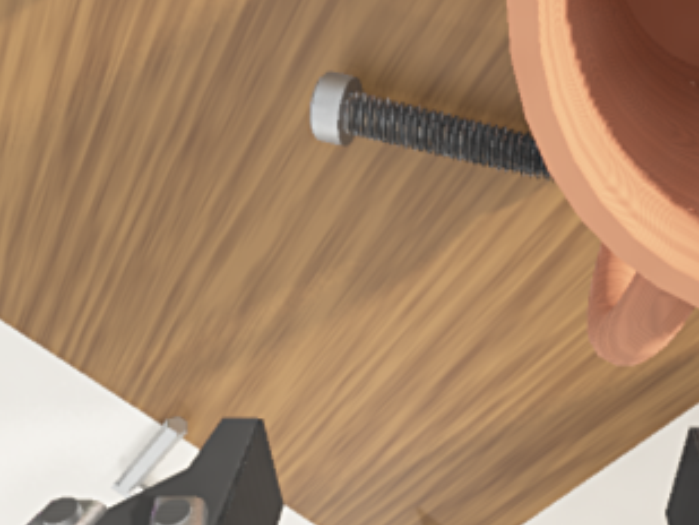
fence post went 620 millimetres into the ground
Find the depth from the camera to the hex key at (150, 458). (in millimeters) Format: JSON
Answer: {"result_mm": 311}
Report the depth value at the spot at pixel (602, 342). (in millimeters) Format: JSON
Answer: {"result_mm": 102}
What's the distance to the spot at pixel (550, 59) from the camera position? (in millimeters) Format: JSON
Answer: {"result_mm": 71}
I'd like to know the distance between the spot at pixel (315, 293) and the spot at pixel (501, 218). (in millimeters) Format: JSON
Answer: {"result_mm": 74}
